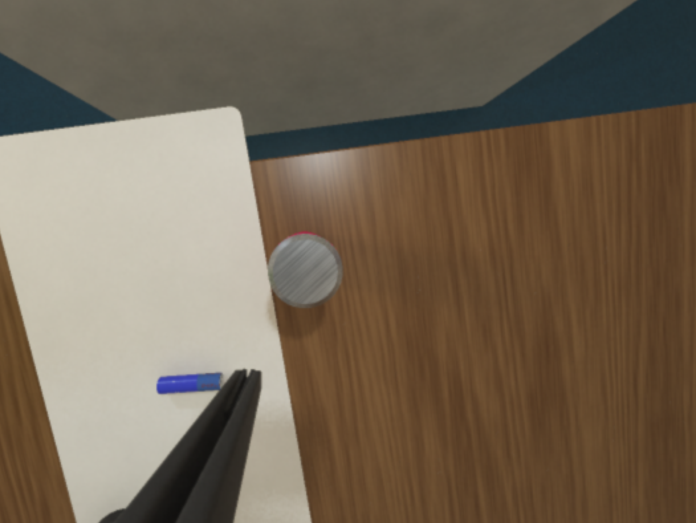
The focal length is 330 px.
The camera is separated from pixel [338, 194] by 36.1cm.
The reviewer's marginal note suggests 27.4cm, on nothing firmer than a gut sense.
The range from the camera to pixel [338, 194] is 36.1cm.
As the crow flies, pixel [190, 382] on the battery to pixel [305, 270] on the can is 21.4cm.
